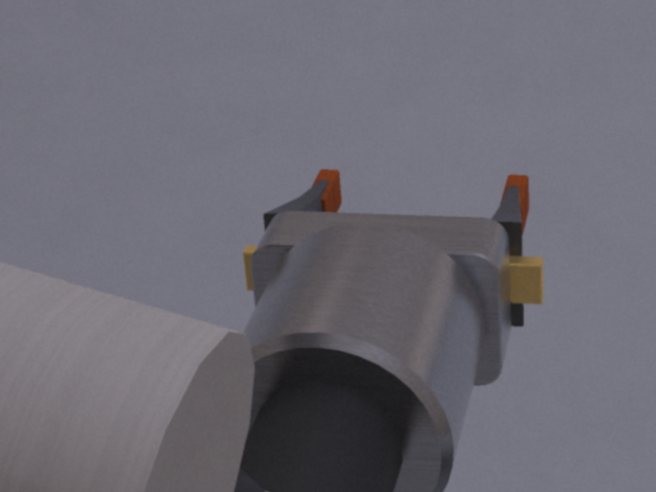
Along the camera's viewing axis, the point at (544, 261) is 105.8 cm out.
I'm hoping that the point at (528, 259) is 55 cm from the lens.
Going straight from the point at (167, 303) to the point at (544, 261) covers 25.1 cm.
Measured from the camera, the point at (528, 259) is 51.9 cm away.
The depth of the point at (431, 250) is 48.5 cm.
